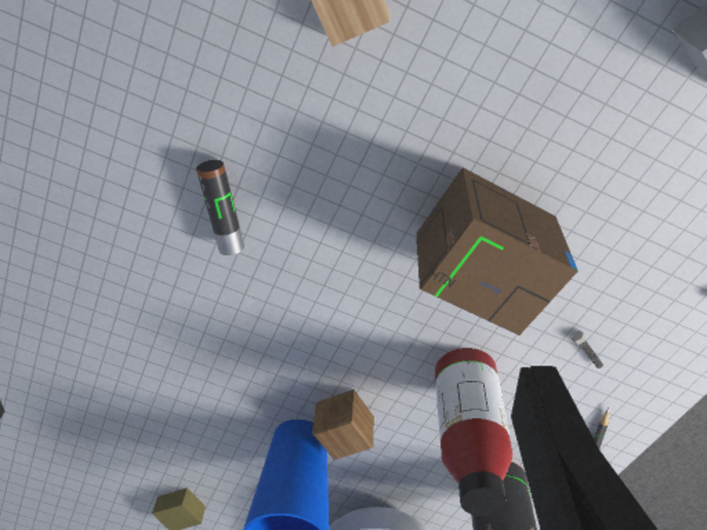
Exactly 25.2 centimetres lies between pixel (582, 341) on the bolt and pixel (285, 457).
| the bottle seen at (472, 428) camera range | 45.3 centimetres |
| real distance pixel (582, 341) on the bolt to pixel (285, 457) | 25.2 centimetres |
